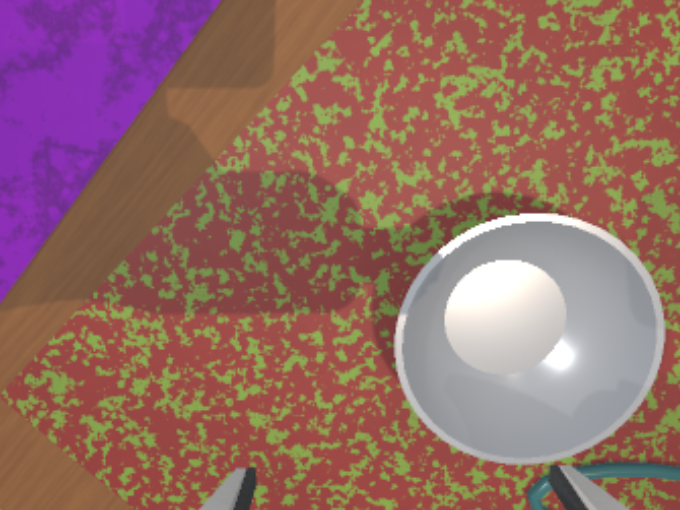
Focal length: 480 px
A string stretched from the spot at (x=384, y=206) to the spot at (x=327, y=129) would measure 4.2 centimeters.
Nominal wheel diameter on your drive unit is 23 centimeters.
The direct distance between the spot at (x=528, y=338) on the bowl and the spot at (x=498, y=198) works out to 6.7 centimeters.
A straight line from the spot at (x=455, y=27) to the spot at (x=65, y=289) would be 21.3 centimeters long.
